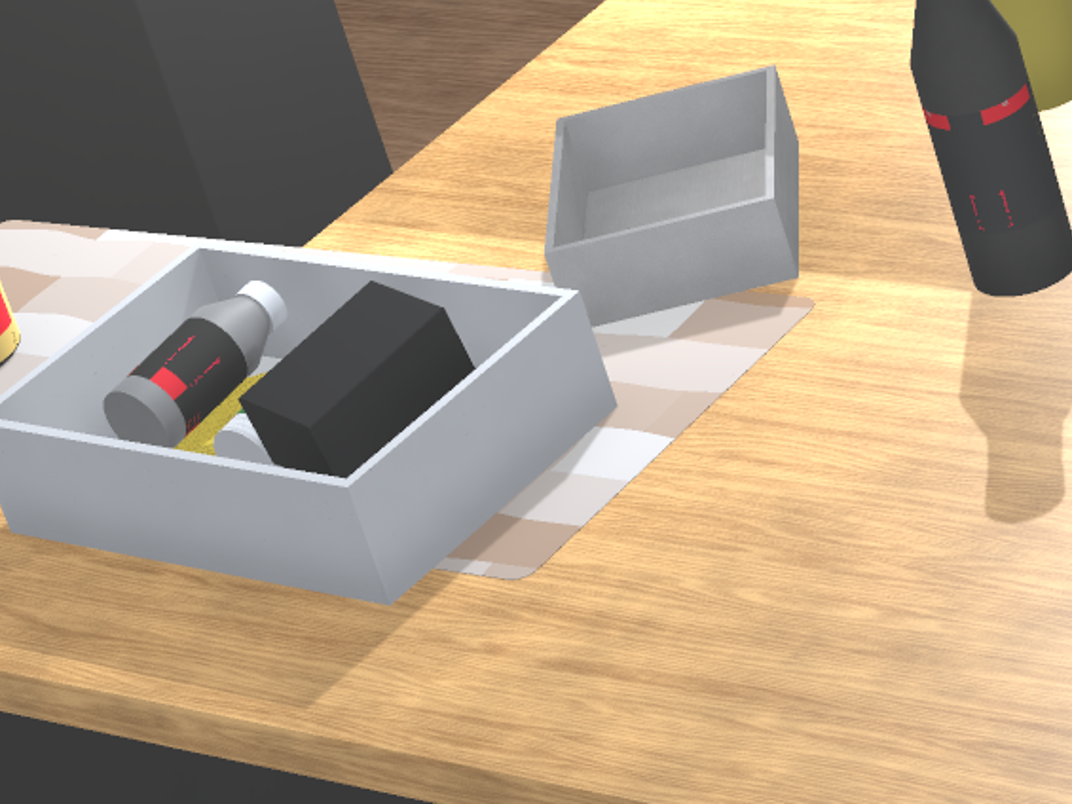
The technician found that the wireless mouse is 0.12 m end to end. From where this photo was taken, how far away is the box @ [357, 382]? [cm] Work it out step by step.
True size ≈ 12.3 cm
Edges: (270, 454), (443, 308)
Size in the image = √((443 - 270)² + (454 - 308)²) = 226 px
Focal length ≈ 5230 px
Distance from the camera = focal length · true size / size in the image = 5230 · 12.3 / 226 = 284.6 cm
